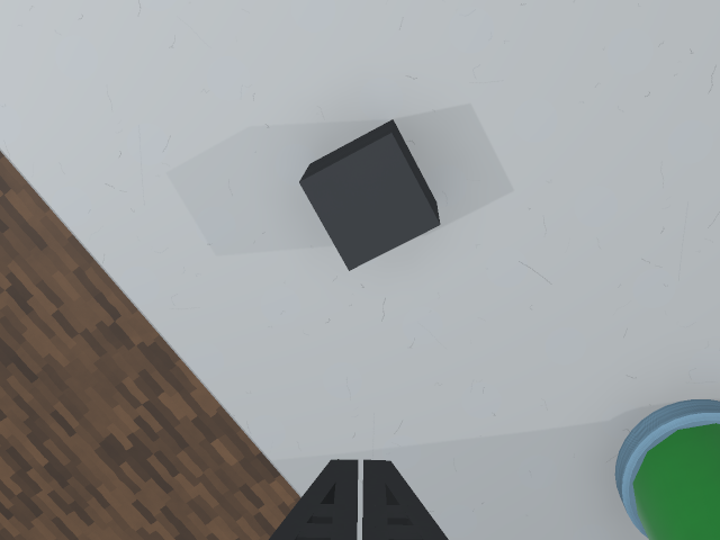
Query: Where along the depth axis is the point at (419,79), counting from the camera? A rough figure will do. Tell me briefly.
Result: Estimated at 45 centimetres.
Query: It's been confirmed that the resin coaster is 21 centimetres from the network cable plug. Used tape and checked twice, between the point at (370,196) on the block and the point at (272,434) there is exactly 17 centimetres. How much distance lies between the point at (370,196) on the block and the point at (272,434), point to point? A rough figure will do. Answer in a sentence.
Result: No need to estimate: it's 17 centimetres.
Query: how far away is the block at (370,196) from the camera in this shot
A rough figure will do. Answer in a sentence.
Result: The depth is 41 centimetres.
